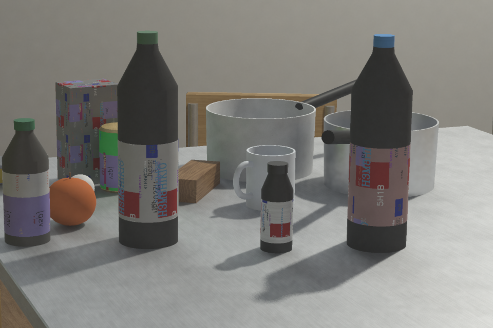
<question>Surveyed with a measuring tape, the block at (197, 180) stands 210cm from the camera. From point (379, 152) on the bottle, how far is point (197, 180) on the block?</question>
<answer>40cm</answer>
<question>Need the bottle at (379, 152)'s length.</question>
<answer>32cm</answer>
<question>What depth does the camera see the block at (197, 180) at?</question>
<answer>210cm</answer>
